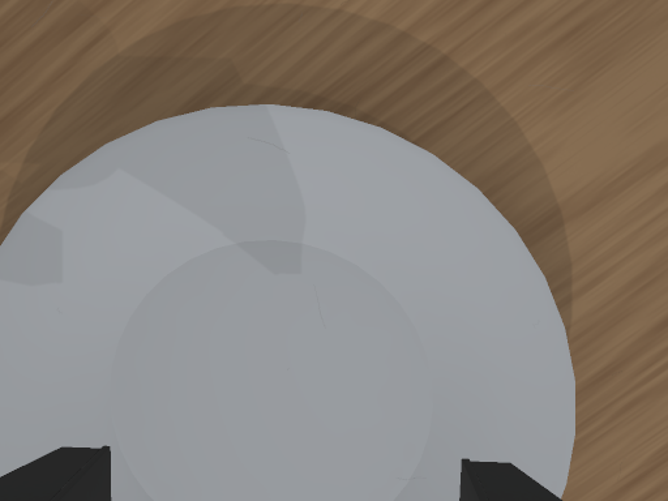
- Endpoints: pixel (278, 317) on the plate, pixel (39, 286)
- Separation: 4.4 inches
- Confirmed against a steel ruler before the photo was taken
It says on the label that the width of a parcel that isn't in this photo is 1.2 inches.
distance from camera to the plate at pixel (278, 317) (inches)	10.8
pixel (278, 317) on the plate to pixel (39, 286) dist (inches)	4.4
